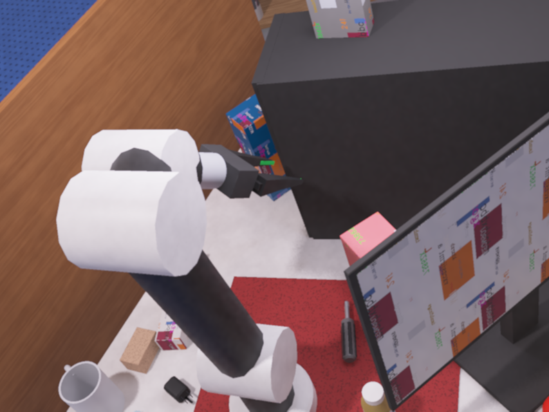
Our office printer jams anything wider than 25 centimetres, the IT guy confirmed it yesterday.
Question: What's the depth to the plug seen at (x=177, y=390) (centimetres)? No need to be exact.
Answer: 116 centimetres

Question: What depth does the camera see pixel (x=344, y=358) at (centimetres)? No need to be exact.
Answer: 112 centimetres

